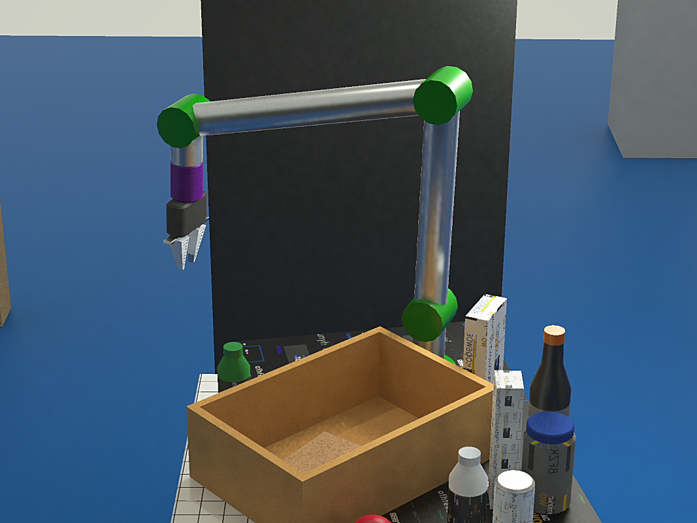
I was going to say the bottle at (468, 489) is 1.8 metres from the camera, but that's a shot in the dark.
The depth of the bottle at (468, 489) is 2 metres.
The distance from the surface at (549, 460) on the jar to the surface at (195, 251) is 0.8 metres.
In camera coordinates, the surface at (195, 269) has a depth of 4.5 metres.
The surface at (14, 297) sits 4.3 metres from the camera.
